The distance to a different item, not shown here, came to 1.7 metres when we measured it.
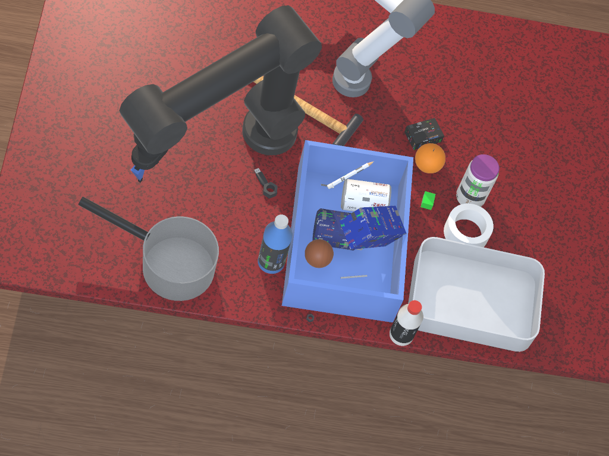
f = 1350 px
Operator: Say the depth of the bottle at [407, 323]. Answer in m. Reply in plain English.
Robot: Relative to the camera, the bottle at [407, 323] sits at a depth of 3 metres.
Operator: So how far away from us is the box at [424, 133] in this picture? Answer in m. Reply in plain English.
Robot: The camera sees the box at [424, 133] at a depth of 3.35 metres.
